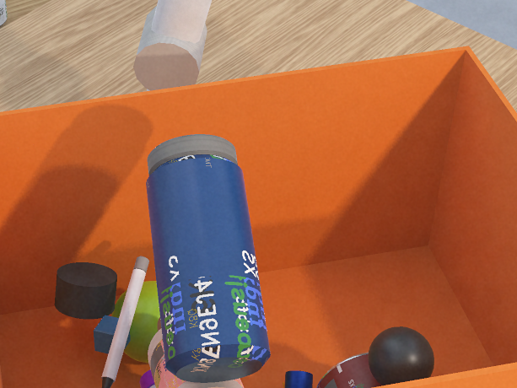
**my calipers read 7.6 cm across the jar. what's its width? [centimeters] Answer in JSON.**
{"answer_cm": 7.6}

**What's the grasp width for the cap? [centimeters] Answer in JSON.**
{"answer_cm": 5.7}

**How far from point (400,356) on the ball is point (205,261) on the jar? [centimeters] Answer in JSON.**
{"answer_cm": 21}

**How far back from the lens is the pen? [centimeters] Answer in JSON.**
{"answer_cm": 104.2}

